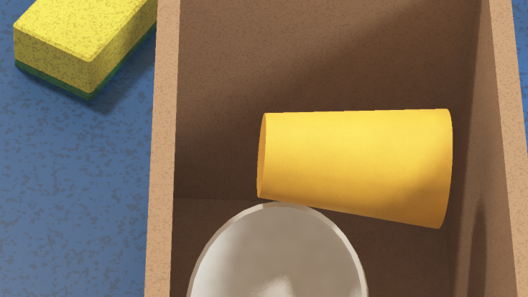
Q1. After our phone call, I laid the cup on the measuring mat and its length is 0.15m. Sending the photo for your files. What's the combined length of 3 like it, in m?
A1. 0.45m.

